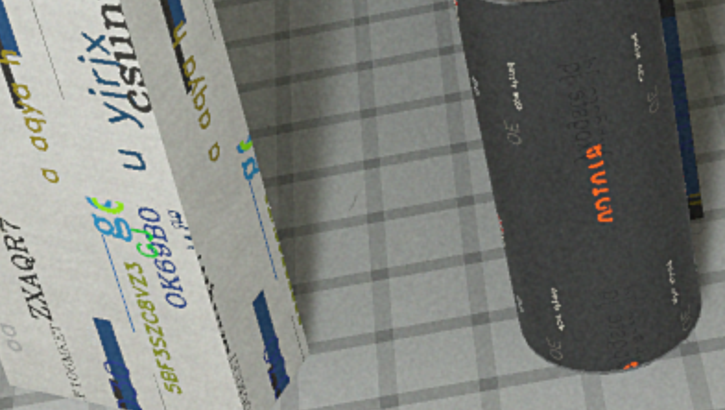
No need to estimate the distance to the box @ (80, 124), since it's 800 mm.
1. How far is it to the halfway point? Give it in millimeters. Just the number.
400
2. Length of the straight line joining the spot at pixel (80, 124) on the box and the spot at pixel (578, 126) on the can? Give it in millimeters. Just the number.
171
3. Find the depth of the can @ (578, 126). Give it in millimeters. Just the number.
783
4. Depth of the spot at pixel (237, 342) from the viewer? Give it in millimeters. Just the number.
849
